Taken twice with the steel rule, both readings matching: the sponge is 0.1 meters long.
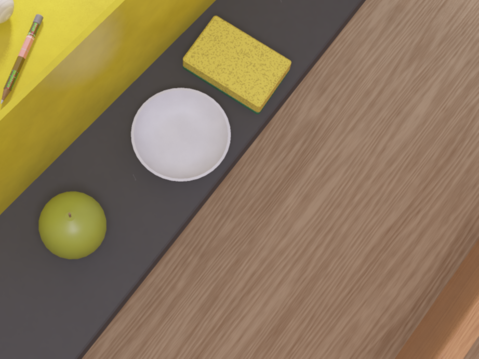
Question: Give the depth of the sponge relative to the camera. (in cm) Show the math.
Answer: Real size = 10.0 cm (your figure)
Edge pixels: (196, 39), (276, 89)
Apparent size = √((276 - 196)² + (89 - 39)²) = 94 px
Focal length ≈ 1220 px
Depth = focal length · real size / apparent size = 1220 · 10.0 / 94 = 129.8 cm
